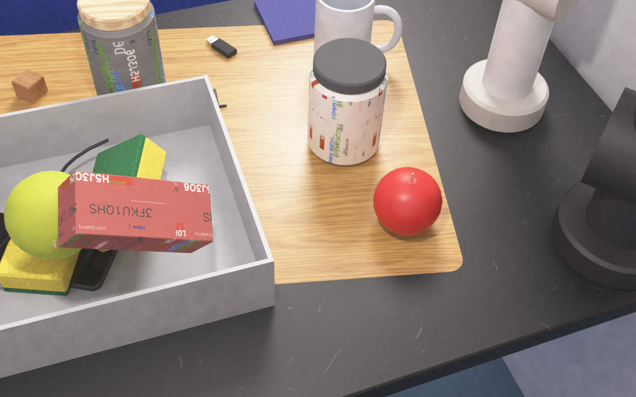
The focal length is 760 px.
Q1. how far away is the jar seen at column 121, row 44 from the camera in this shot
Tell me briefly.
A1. Roughly 79 centimetres from the viewpoint.

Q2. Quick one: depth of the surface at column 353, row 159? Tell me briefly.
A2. Depth: 84 centimetres.

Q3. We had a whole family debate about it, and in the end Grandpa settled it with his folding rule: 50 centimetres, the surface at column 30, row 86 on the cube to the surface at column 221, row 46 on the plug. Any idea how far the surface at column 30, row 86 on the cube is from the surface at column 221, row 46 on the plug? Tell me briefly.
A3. From what you told me, 50 centimetres.

